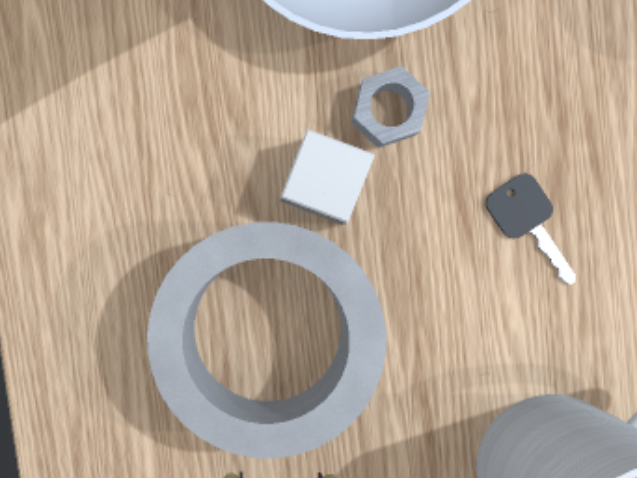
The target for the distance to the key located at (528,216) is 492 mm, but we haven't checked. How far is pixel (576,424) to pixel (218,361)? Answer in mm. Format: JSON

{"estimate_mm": 170}

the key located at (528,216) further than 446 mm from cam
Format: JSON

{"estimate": false}

